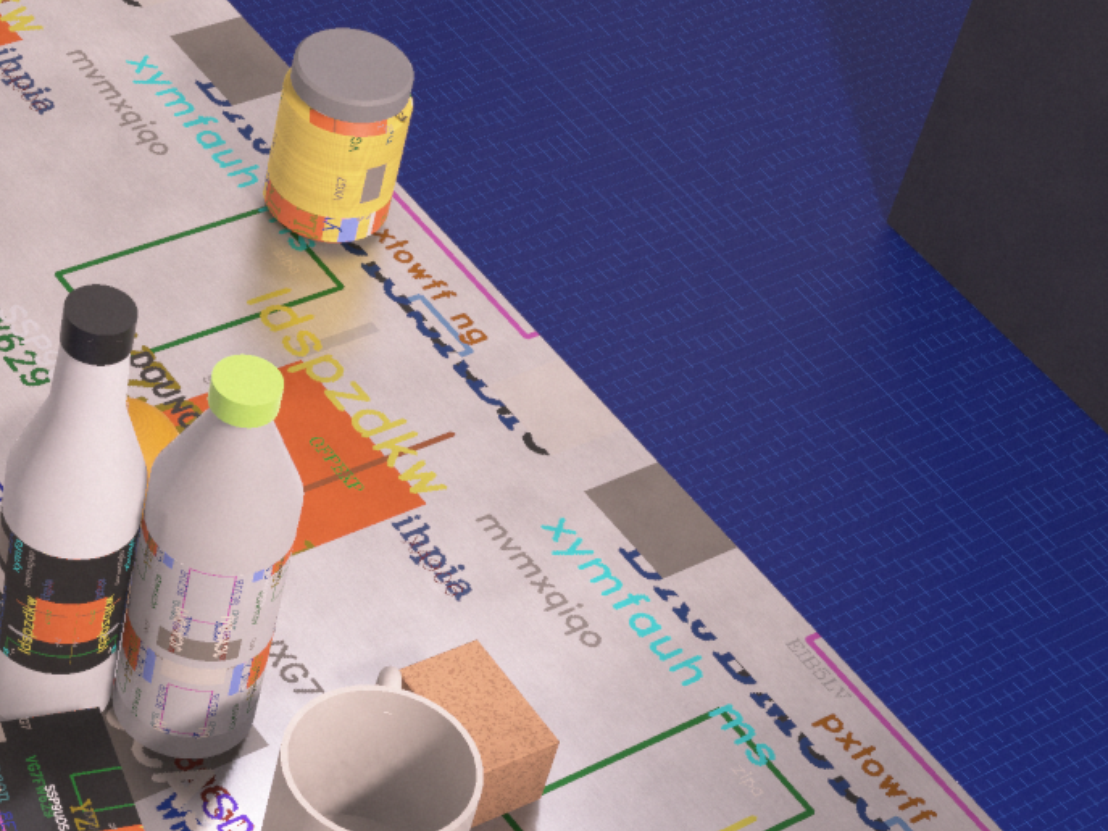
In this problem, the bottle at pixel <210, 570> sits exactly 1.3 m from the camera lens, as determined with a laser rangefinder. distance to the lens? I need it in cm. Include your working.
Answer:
Depth = 130.0 cm (from the question)
There's nothing to calculate: the depth is 130.0 cm.
